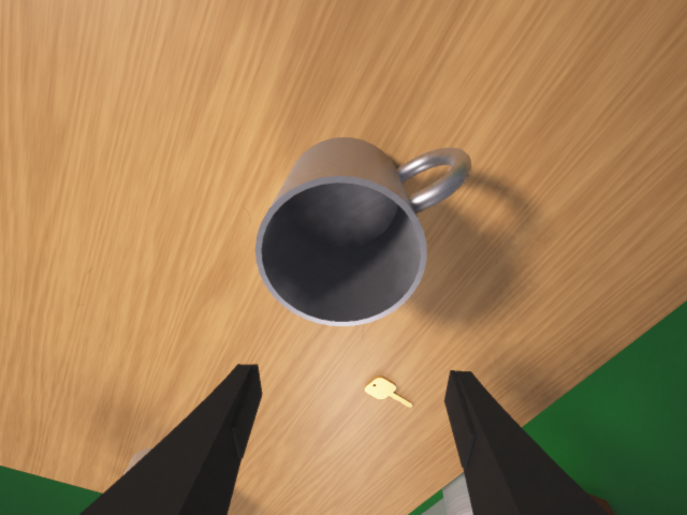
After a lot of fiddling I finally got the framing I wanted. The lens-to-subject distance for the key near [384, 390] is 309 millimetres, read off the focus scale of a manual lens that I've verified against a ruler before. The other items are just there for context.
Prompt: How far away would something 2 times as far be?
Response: 618 millimetres

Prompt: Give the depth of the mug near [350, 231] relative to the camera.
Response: 232 millimetres

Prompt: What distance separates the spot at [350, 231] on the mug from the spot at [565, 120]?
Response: 142 millimetres

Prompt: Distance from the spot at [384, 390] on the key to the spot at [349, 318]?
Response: 167 millimetres

